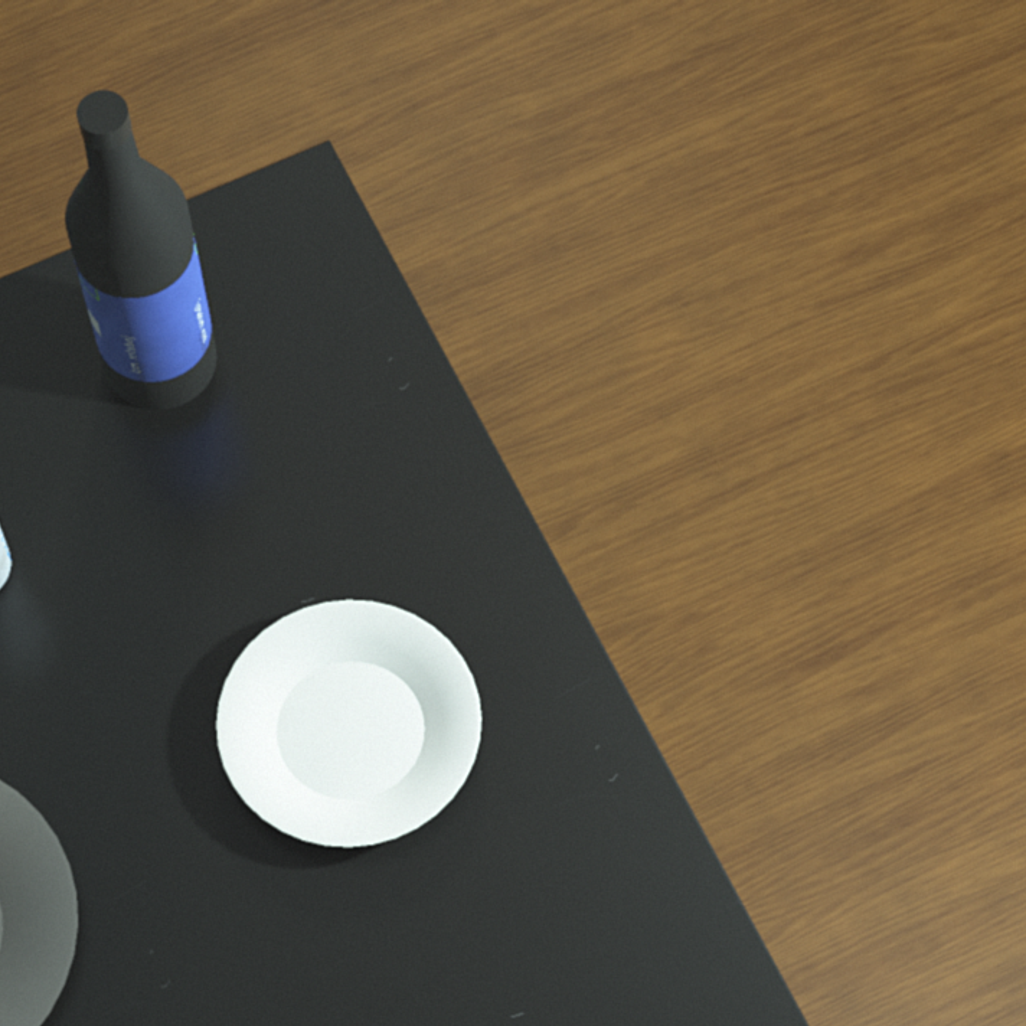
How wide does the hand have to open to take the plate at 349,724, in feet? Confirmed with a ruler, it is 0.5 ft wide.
0.5
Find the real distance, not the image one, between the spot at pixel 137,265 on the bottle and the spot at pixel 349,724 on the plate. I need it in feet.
1
